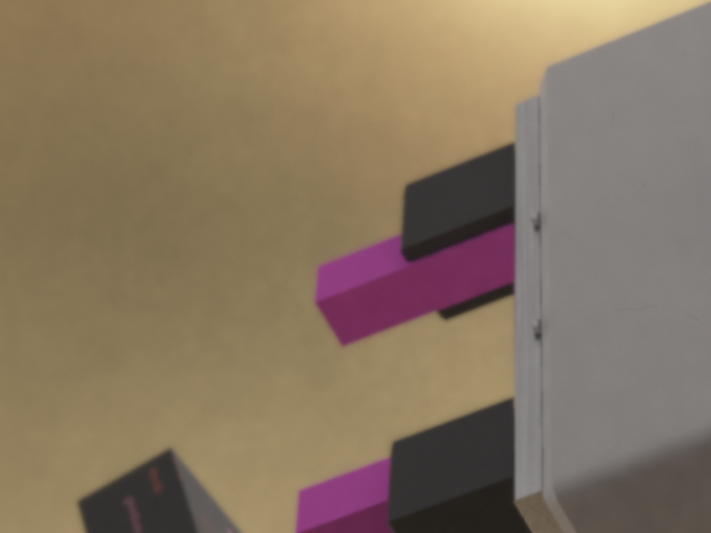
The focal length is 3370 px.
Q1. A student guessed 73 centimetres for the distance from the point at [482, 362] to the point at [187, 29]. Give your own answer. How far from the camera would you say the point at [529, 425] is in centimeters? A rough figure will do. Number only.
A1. 58

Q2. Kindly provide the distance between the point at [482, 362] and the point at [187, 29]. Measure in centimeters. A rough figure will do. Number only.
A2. 53

